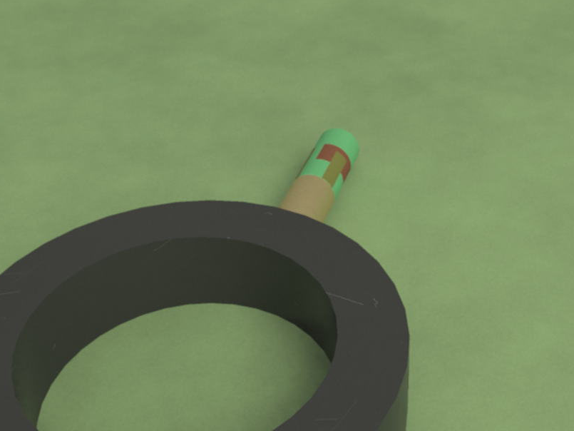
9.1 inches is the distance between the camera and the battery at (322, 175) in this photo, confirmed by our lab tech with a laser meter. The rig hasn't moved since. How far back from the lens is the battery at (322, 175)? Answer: 9.1 inches
